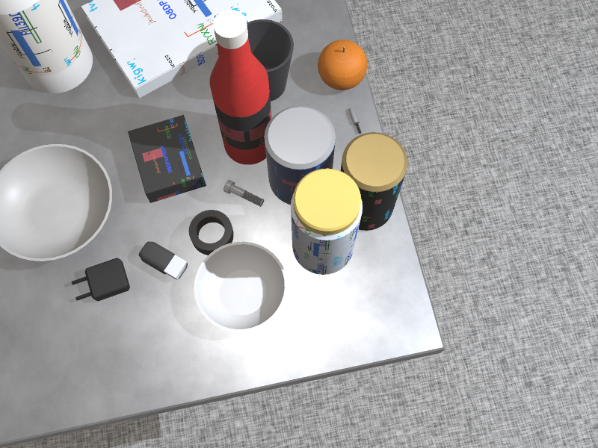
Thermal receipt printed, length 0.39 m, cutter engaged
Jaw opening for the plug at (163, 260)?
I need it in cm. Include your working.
Distance from the camera ≈ 75.9 cm
Edges: (157, 270), (168, 250)
Apparent size = √((168 - 157)² + (270 - 250)²) = 23 px
Focal length ≈ 690 px
True size = distance from the camera · apparent size / focal length = 75.9 · 23 / 690 = 2.5 cm
